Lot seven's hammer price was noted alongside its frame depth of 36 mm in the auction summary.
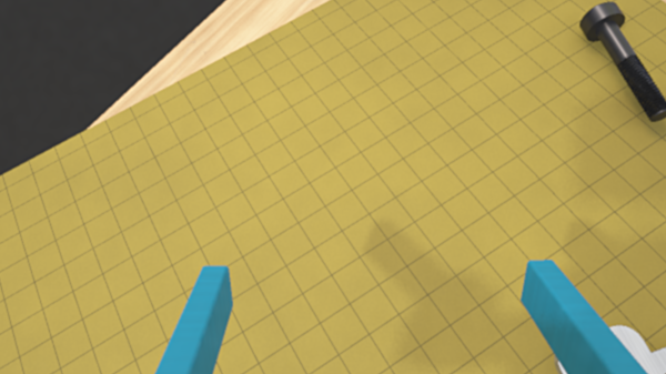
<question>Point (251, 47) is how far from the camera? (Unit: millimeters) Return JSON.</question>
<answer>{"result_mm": 216}</answer>
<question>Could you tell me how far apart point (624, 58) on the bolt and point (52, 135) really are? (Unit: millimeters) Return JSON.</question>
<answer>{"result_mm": 545}</answer>
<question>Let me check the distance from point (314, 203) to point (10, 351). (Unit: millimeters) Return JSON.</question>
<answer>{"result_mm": 121}</answer>
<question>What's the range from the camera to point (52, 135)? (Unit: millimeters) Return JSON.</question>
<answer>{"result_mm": 516}</answer>
